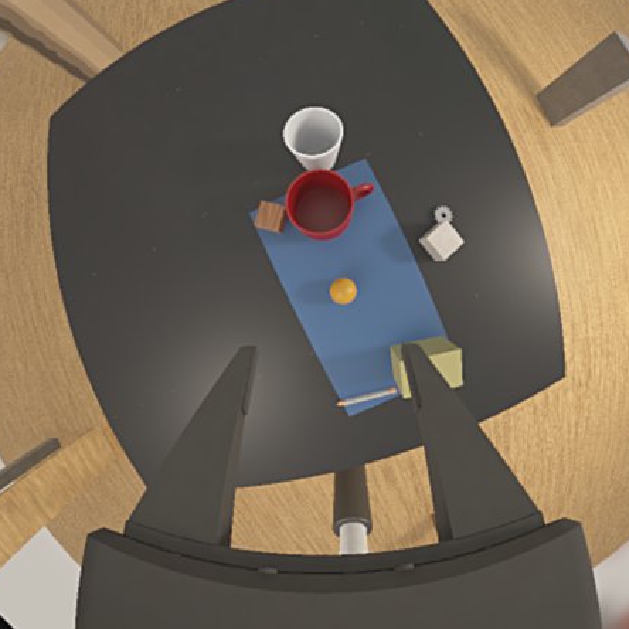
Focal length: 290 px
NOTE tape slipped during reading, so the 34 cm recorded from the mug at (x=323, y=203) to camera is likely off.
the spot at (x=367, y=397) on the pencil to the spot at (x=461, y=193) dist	38.5 cm.
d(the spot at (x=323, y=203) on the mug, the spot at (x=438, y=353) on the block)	28.8 cm.
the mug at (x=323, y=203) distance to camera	43.7 cm.
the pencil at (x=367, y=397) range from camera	47.8 cm.
